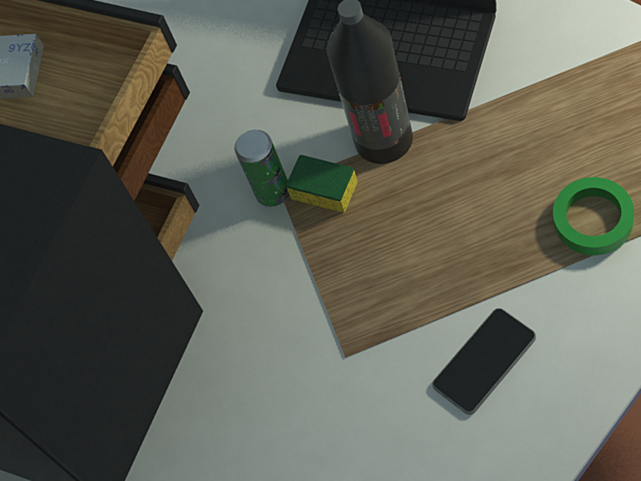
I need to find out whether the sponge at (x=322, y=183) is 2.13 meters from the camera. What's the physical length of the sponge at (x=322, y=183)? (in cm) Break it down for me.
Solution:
Distance from the camera ≈ 180.2 cm
Endpoints: (291, 175), (352, 191)
Size in pixels = √((352 − 291)² + (191 − 175)²) = 63 px
Focal length ≈ 1260 px
Actual size = distance from the camera × size in pixels ÷ focal length = 180.2 × 63 ÷ 1260 = 9.0 cm
